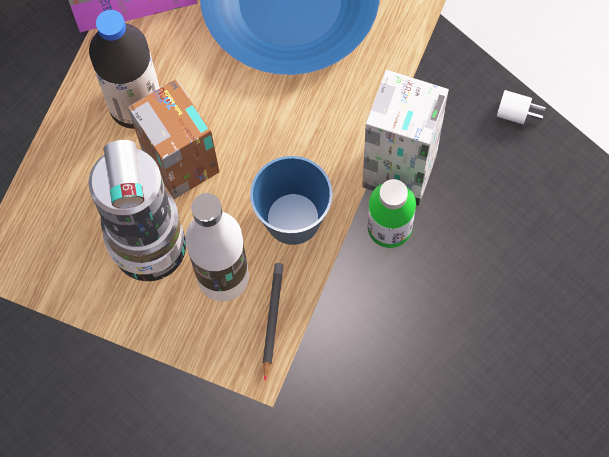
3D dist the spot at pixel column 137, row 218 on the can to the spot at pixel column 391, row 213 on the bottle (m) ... 0.29
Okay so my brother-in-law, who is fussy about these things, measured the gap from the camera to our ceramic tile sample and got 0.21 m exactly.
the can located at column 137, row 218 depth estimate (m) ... 1.46
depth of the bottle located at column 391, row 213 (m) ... 1.57
